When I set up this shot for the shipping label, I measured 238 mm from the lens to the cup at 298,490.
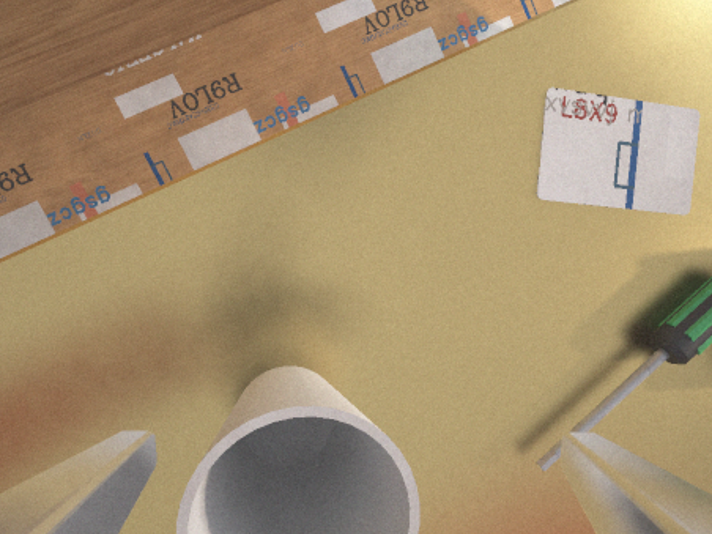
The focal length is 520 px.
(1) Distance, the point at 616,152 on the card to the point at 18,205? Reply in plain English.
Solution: The 3D distance between the point at 616,152 on the card and the point at 18,205 comes to 1022 mm.
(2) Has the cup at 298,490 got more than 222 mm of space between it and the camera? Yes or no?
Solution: yes
